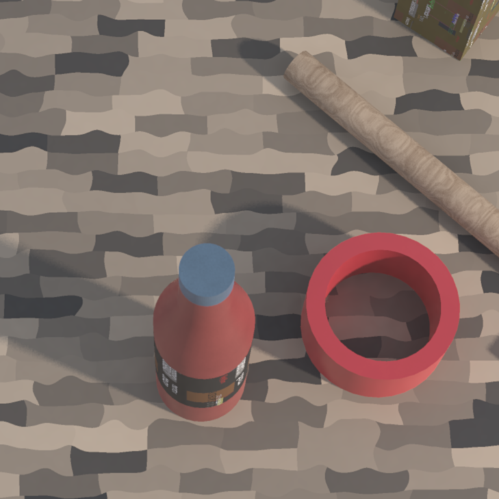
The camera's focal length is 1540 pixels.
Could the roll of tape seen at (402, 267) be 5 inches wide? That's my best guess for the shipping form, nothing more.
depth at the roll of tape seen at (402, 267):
40.8 inches
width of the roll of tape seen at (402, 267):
3.9 inches
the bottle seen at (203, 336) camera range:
34.2 inches
